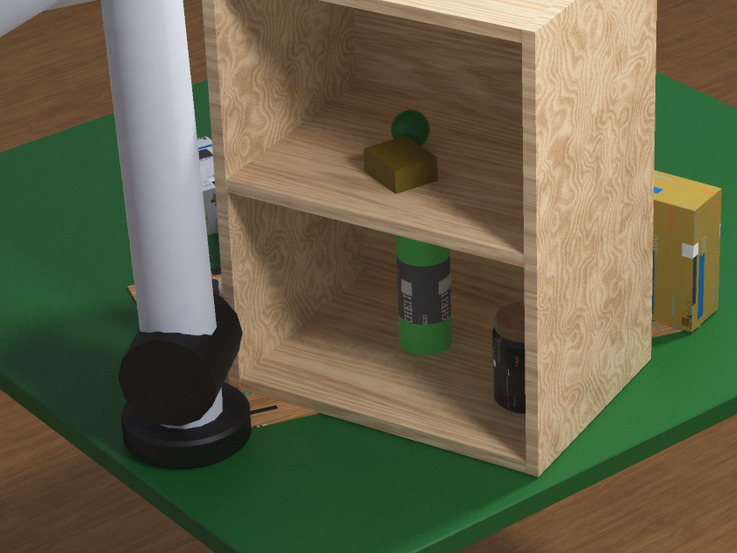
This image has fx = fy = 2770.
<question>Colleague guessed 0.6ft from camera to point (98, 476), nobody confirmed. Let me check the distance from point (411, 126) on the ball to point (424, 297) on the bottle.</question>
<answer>0.7ft</answer>
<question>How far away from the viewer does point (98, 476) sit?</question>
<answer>15.1ft</answer>
